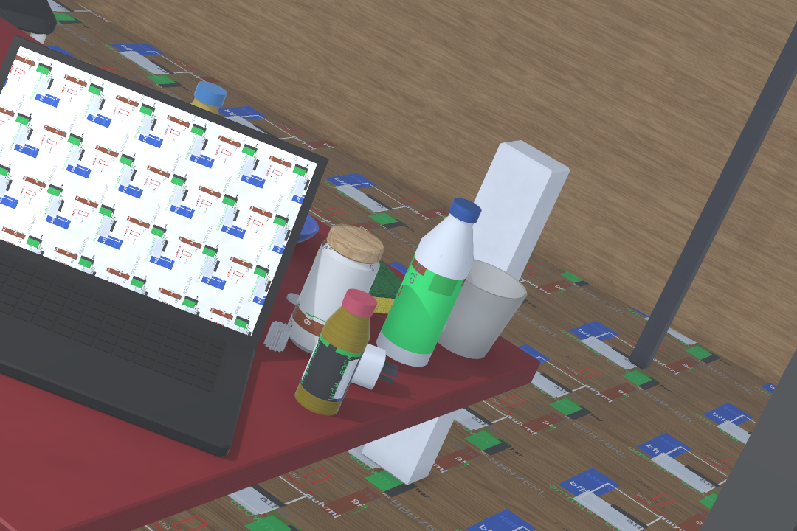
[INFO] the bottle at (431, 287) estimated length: 0.6 feet.
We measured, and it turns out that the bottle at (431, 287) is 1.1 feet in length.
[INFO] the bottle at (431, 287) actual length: 1.1 feet.
